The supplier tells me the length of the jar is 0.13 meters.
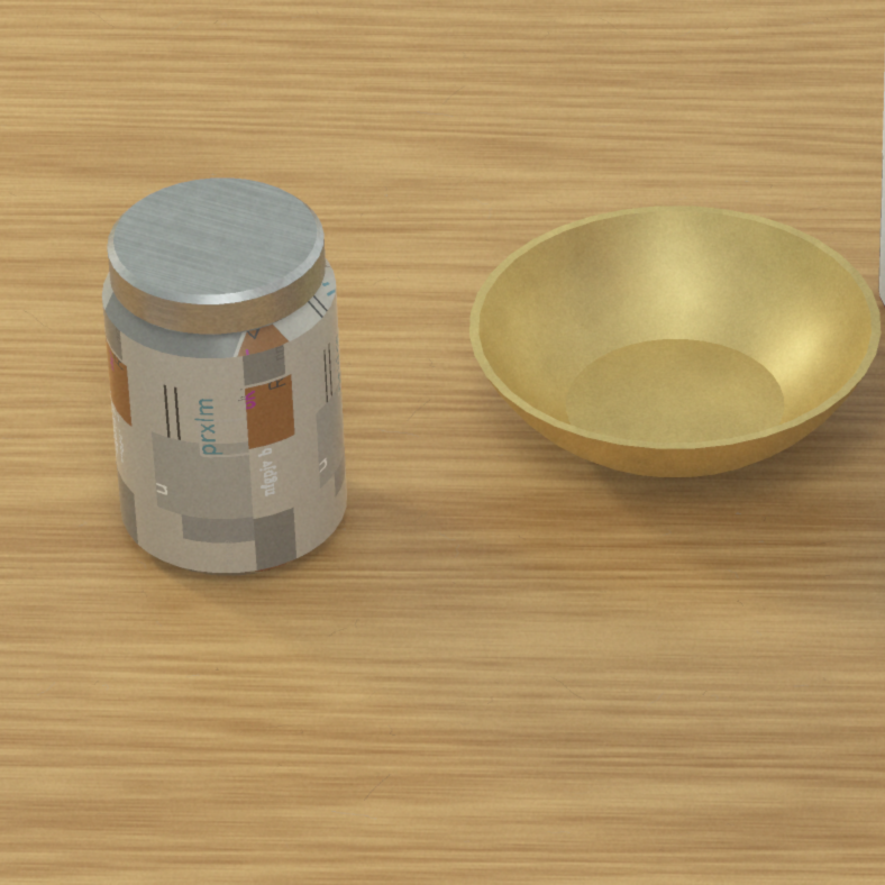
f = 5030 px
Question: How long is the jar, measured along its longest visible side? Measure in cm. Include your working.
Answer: Actual size = 13.0 cm (your figure)
There's nothing to calculate: the length is 13.0 cm.
